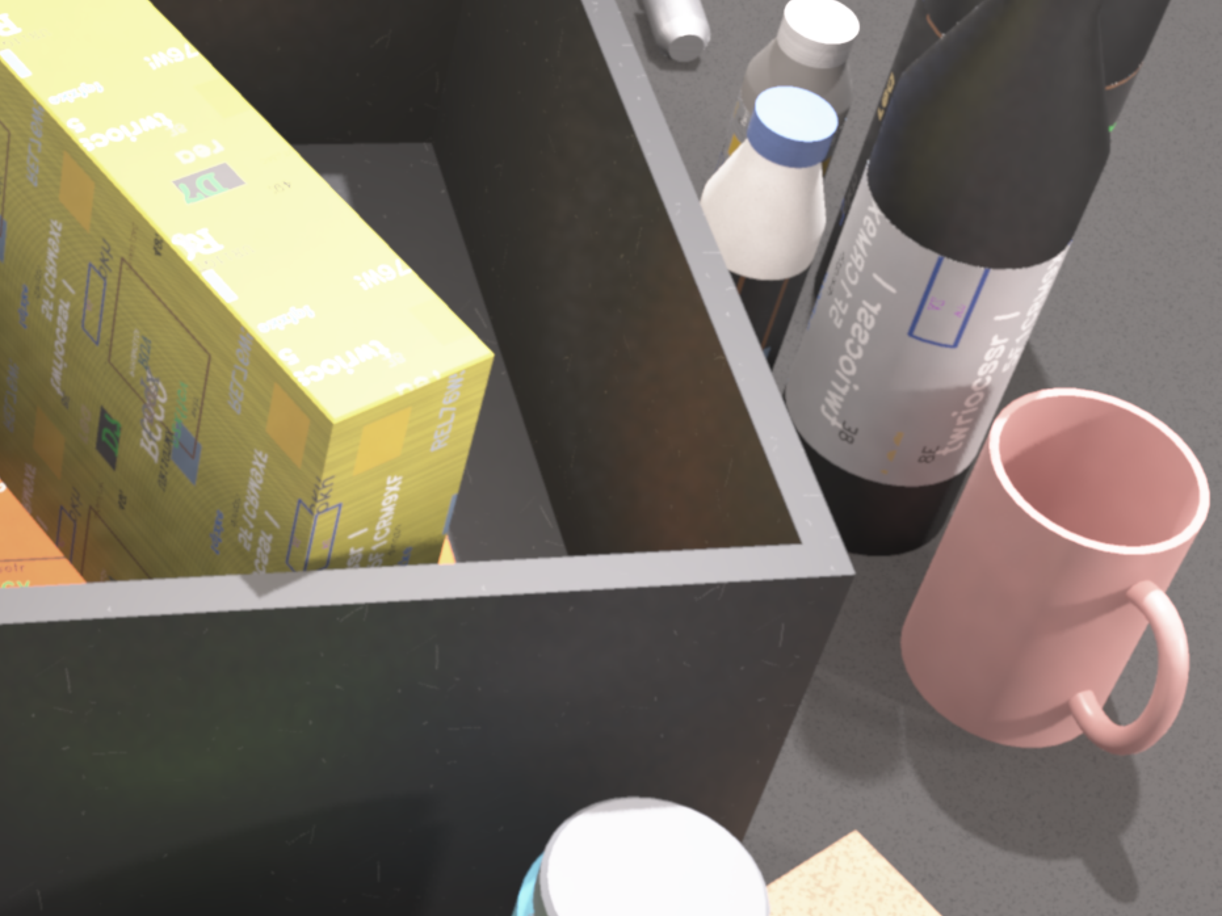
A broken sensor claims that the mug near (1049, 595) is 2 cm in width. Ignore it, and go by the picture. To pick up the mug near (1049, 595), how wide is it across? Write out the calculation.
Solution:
Distance from the camera ~ 96.4 cm
Opposite edges: (949, 523), (1182, 627)
Apparent size = sqrt((1182 - 949)**2 + (627 - 523)**2) = 255 px
Focal length ~ 2800 px
Actual size = distance from the camera * apparent size / focal length = 96.4 * 255 / 2800 = 8.8 cm
